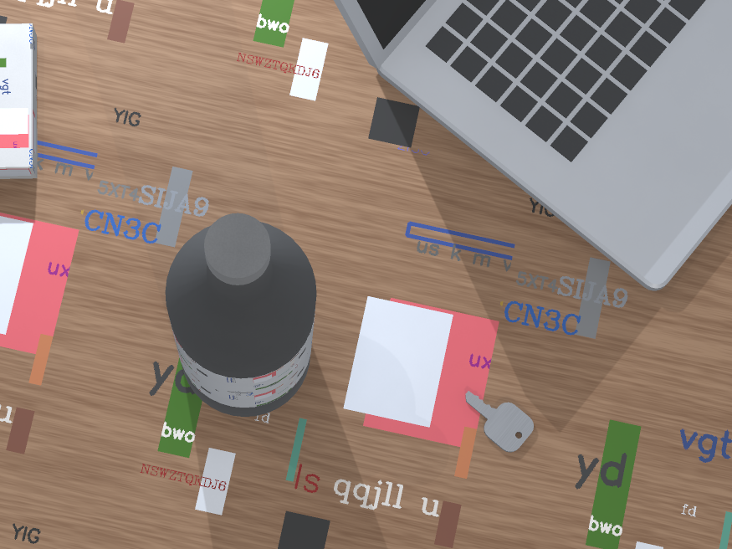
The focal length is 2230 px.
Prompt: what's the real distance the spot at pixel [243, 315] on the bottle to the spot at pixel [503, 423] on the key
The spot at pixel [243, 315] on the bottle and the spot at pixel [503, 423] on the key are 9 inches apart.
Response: 9 inches.

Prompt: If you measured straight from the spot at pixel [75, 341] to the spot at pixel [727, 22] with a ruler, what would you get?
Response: 14 inches.

